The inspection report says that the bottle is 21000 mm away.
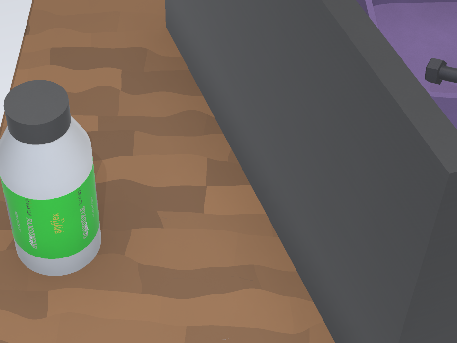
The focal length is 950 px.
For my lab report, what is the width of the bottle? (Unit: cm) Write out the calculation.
21000 mm can't be right, so I'll go by the picture.
Depth ≈ 46.2 cm
Endpoints: (2, 186), (93, 168)
Size in the image = √((93 − 2)² + (186 − 168)²) = 93 px
Physical size = depth × size in the image / focal length = 46.2 × 93 / 950 = 4.5 cm
